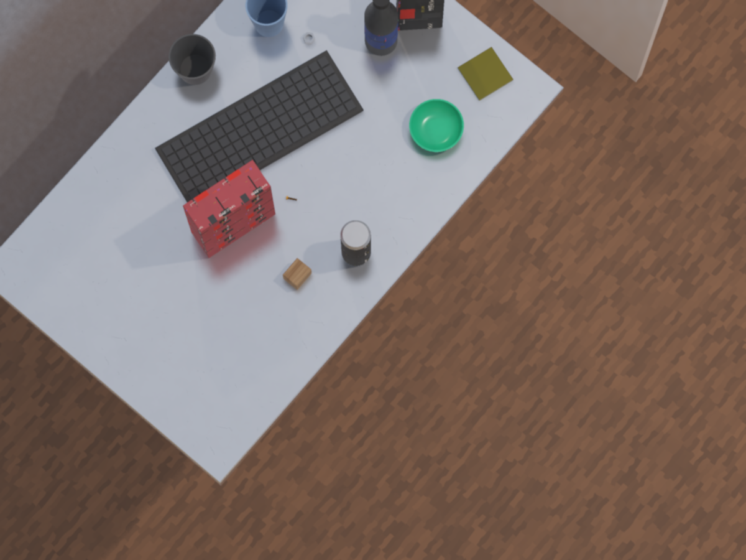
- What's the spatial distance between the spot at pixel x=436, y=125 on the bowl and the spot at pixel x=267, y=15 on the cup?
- 0.37 metres
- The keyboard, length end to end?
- 0.36 metres
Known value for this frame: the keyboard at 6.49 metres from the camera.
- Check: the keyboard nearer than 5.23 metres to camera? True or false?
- False
